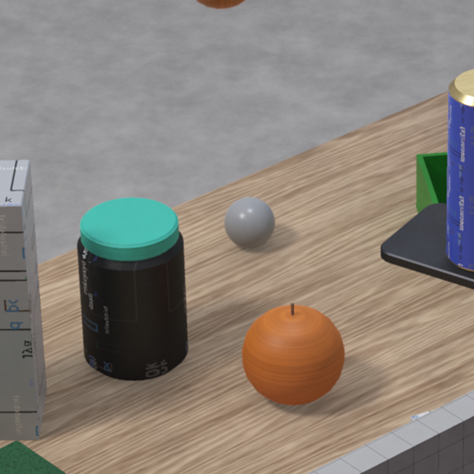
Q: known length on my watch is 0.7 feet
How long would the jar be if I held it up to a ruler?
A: about 0.5 feet
